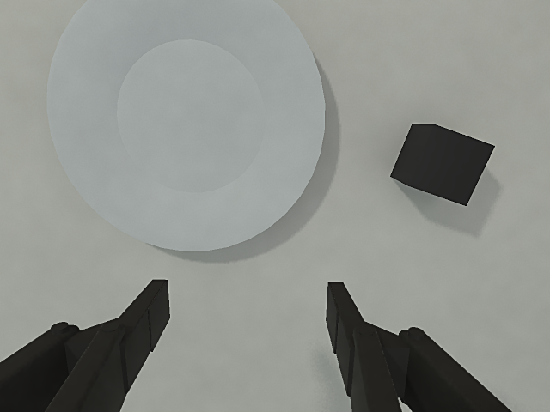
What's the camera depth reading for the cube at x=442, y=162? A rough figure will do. 21 cm or so.
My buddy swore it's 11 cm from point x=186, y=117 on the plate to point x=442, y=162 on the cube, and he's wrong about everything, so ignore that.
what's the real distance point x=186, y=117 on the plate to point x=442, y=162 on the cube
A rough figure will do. Around 16 cm.
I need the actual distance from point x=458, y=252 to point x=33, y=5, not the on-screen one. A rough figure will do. Somewhere around 33 cm.
